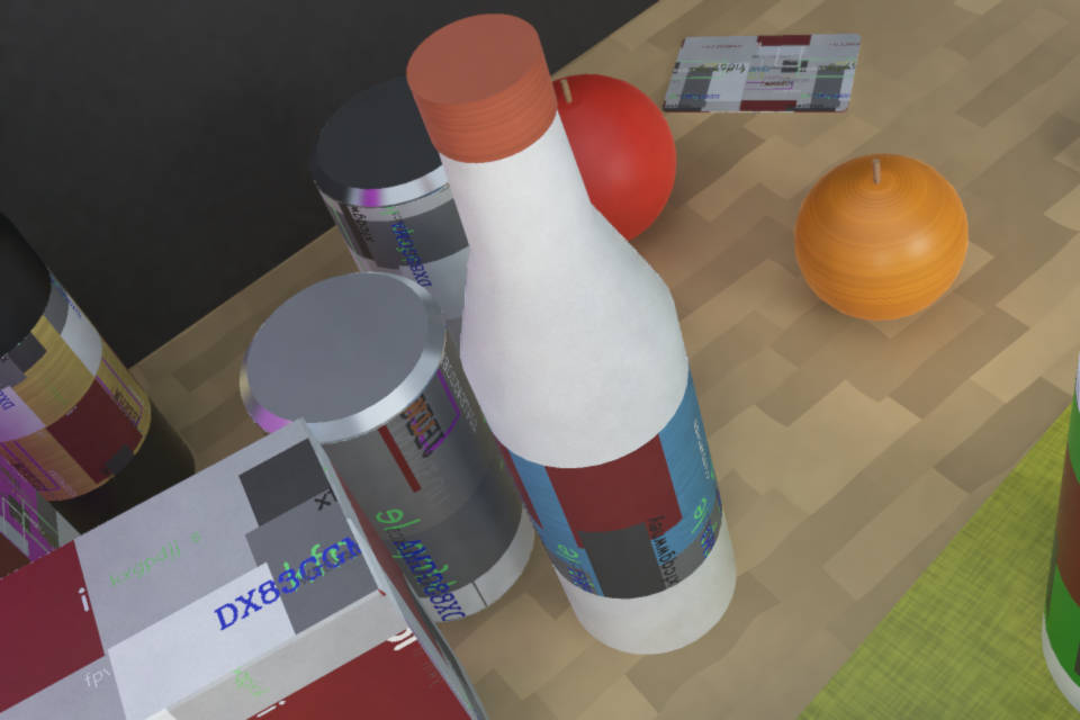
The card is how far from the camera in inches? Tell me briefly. Looks like 24 inches.
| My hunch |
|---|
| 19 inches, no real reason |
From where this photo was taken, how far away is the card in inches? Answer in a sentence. The card sits about 24 inches away.
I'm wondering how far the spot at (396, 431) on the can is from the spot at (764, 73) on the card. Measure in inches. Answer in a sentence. I get 12 inches.
